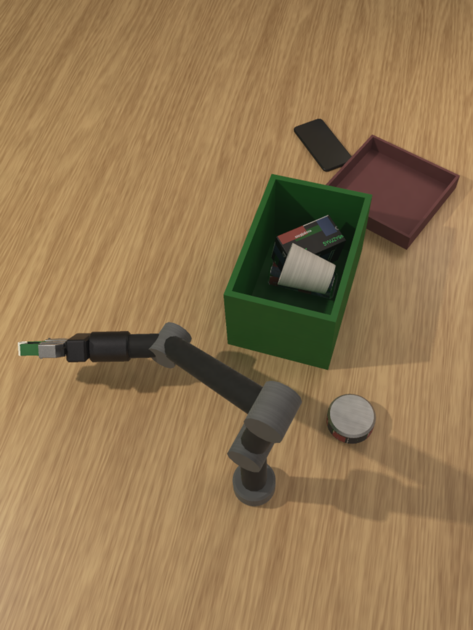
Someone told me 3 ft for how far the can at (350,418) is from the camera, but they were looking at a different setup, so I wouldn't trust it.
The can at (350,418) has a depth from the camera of 4 ft.
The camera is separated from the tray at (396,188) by 5 ft.
